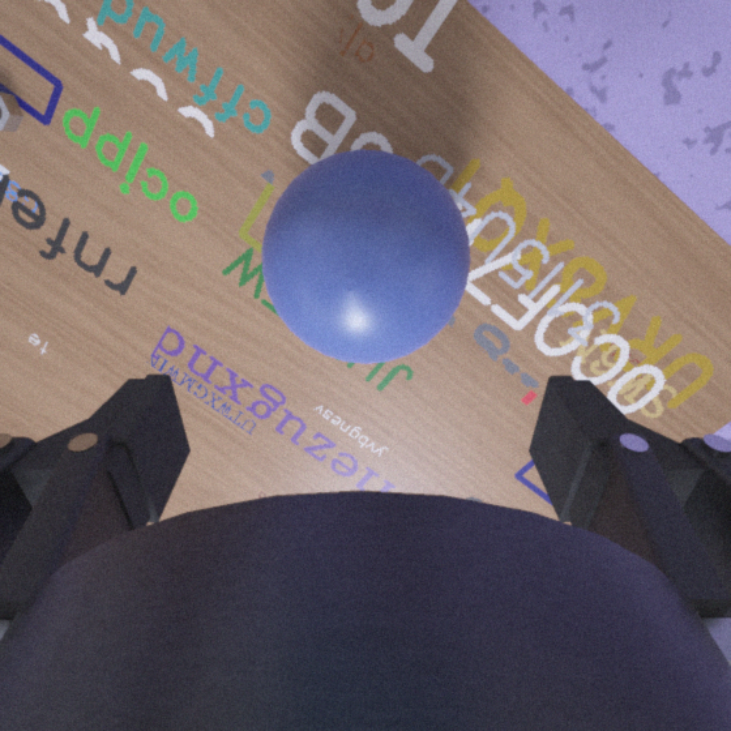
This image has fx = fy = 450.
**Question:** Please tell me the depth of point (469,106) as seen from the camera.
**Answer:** roughly 155 mm

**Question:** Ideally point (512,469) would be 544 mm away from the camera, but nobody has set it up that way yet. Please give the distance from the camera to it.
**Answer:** roughly 208 mm

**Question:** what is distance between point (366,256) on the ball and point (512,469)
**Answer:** roughly 137 mm

